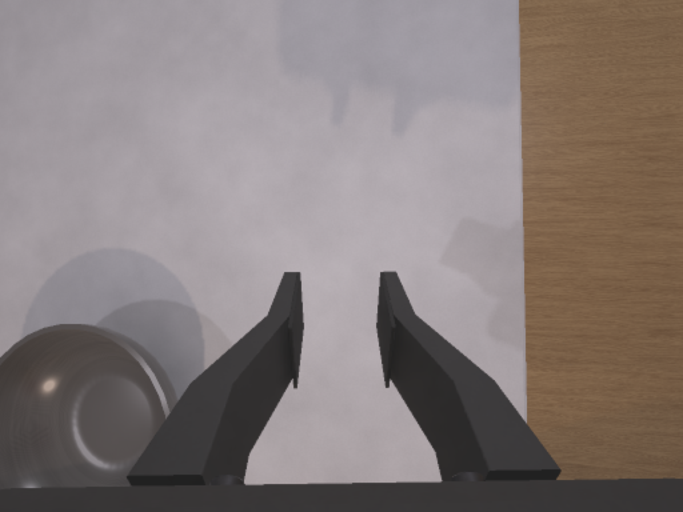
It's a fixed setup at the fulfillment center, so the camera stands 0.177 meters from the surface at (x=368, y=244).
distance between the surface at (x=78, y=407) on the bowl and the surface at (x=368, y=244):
0.184 meters.
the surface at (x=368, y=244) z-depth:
0.177 meters.
